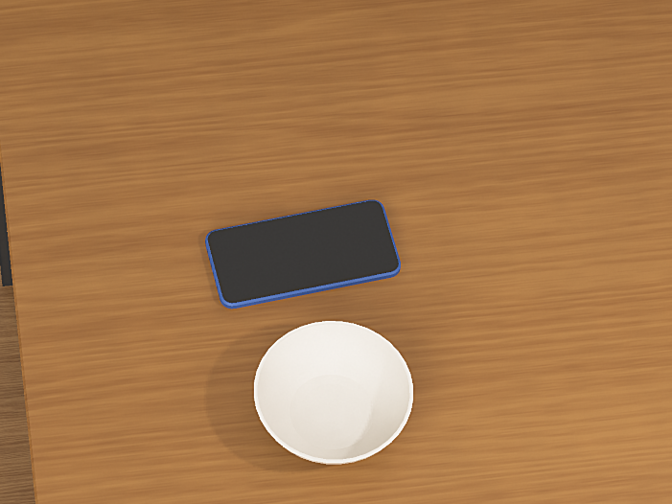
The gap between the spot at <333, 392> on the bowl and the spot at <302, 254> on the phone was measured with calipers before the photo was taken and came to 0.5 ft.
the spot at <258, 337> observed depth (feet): 9.9
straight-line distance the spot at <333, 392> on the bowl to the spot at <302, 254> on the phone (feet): 0.5
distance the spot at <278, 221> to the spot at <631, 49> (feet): 1.4
